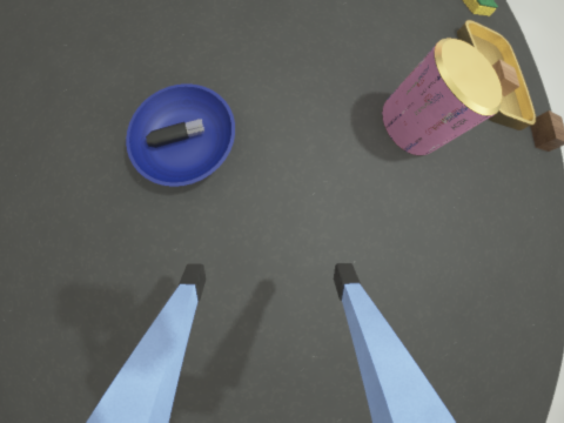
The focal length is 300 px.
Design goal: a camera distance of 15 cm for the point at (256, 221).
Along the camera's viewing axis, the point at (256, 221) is 25 cm out.
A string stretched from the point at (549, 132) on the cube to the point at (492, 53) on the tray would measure 15 cm.
